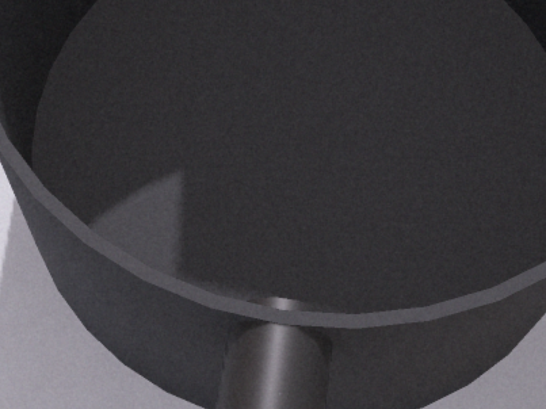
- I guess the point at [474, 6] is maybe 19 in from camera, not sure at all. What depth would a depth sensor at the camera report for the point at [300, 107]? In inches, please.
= 15
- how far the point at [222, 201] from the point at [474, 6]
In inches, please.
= 4
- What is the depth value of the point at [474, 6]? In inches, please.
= 16
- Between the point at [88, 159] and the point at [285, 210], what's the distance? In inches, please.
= 2
